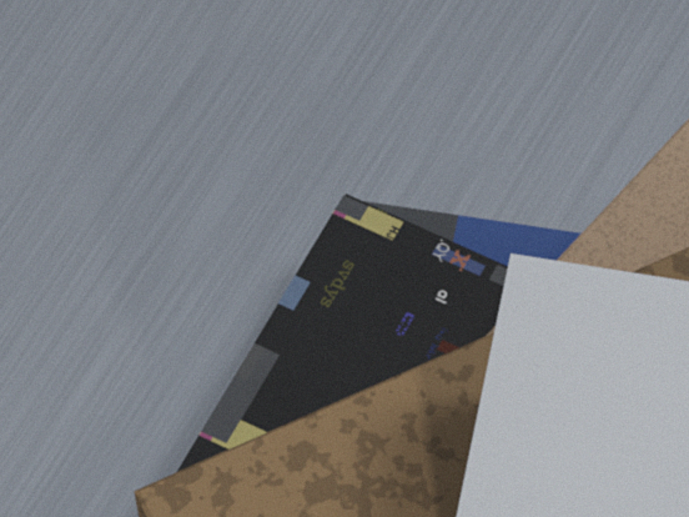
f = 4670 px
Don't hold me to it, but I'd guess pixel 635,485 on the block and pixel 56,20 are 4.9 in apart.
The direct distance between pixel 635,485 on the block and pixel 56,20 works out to 10.8 in.
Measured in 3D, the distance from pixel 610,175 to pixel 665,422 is 8.4 in.
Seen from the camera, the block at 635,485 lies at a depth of 29.3 in.
